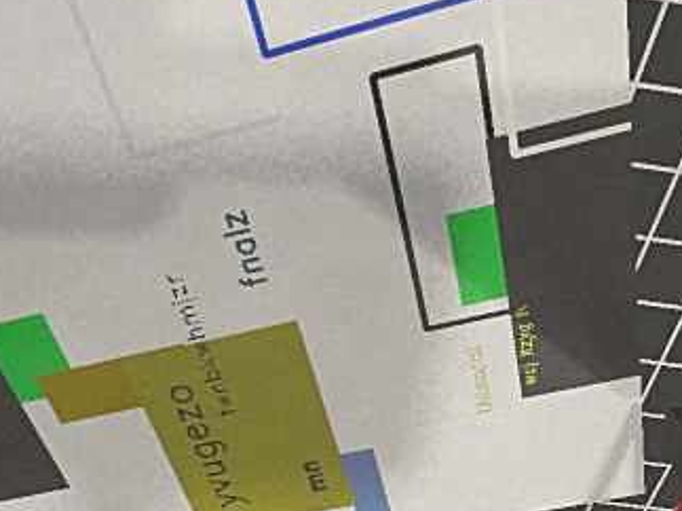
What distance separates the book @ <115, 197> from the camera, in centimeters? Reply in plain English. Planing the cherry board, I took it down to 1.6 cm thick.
The book @ <115, 197> has a depth from the camera of 9.7 cm.
